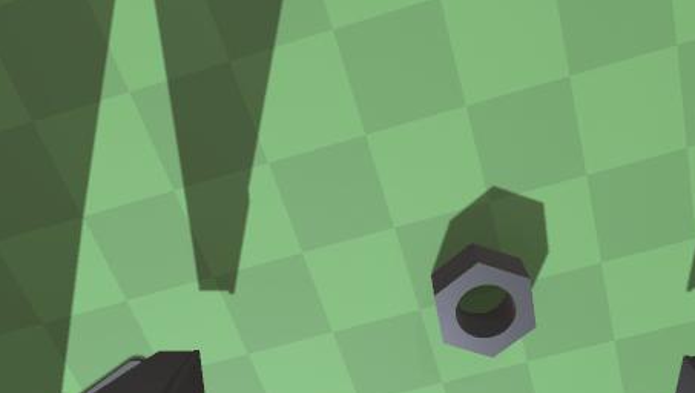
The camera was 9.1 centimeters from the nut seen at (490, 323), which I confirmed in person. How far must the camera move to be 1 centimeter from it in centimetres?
Going by the figure you gave, it's 8.1 centimeters.
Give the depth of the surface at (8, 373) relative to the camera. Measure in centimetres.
That's 10.4 centimeters.
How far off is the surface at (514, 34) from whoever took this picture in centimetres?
That's 8.1 centimeters.
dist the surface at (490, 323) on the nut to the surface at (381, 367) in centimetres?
Straight line: 2.1 centimeters.
